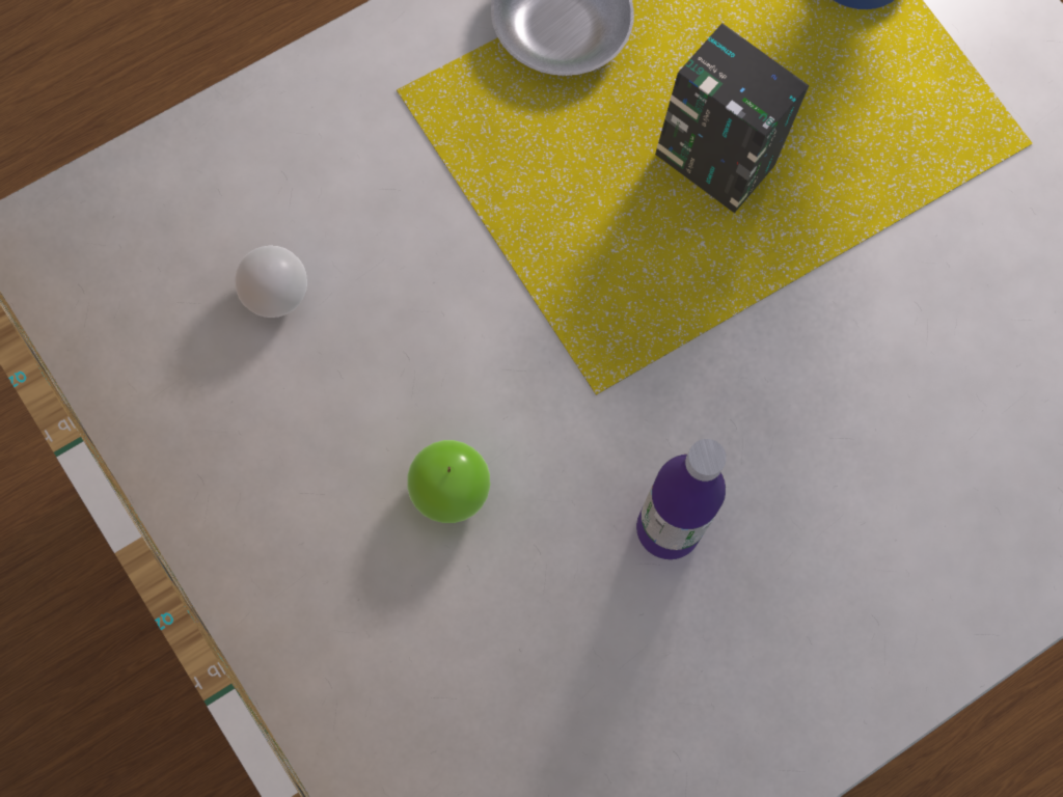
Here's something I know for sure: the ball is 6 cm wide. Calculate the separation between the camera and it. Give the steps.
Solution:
Actual span ≈ 6.0 cm (your figure)
Edge pixels: (235, 281), (306, 281)
Span in pixels = 306 - 235 = 71 px
Focal length ≈ 1690 px
Distance = focal length · actual span / span in pixels = 1690 · 6.0 / 71 = 142.8 cm
